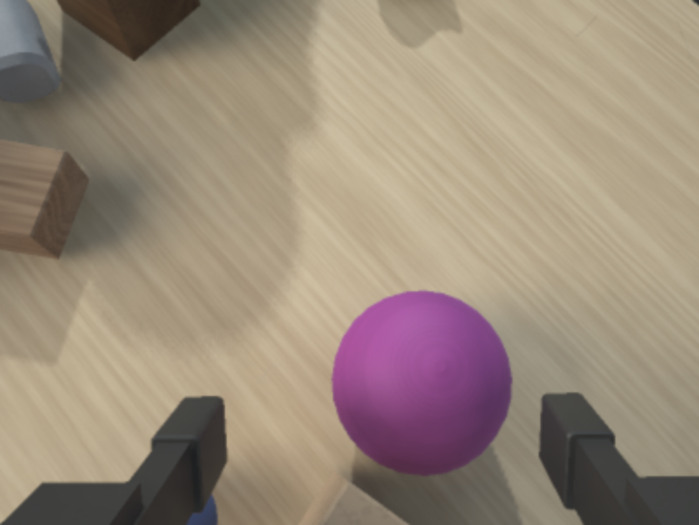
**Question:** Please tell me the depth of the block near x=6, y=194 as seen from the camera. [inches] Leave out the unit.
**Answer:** 7.6

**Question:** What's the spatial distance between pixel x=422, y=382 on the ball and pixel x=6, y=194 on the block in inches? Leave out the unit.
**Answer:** 6.1

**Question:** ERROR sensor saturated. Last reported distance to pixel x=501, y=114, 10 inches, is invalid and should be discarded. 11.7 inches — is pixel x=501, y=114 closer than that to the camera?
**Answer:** Yes.

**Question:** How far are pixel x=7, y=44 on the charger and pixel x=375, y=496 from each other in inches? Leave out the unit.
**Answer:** 8.3

